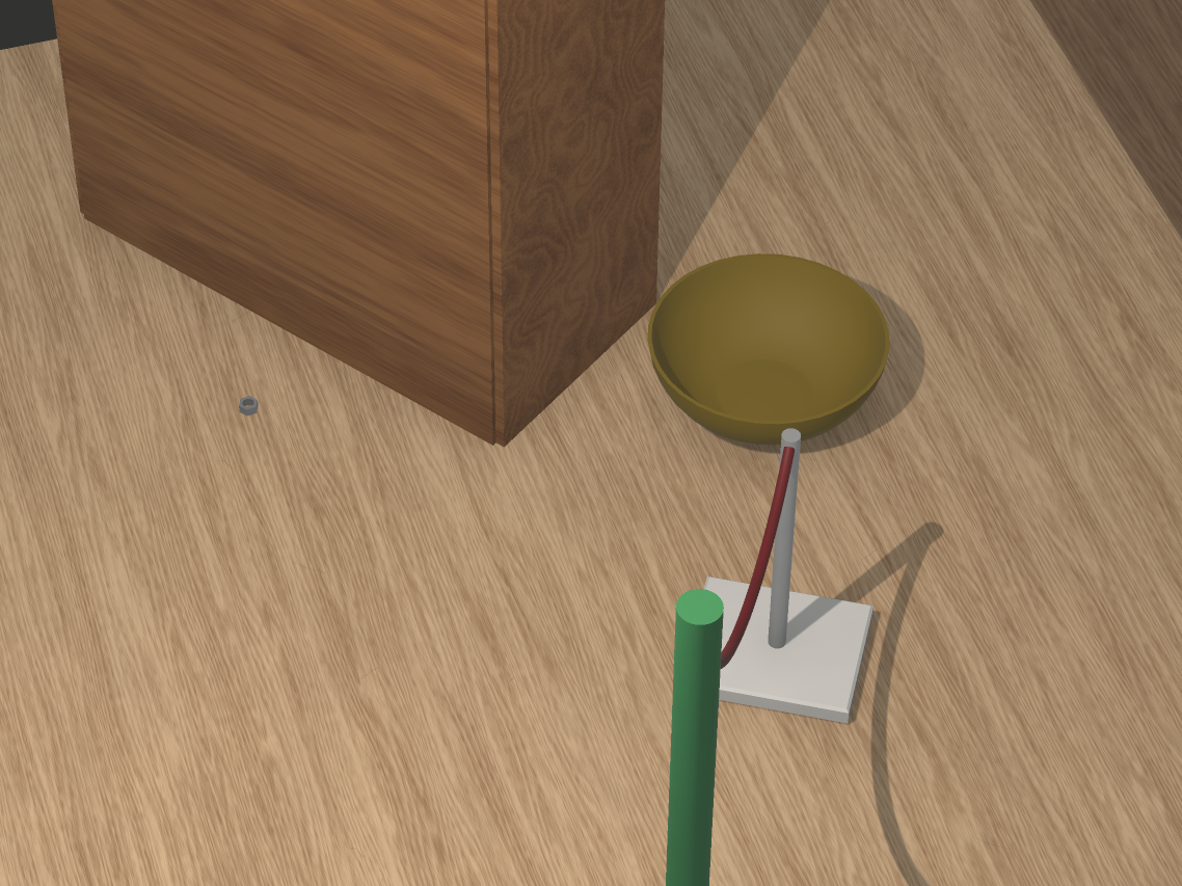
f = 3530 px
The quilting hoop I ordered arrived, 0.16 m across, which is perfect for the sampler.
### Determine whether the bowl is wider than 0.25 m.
Nope.

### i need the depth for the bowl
Approximately 2.65 m.

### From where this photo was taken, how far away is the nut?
Approximately 2.62 m.

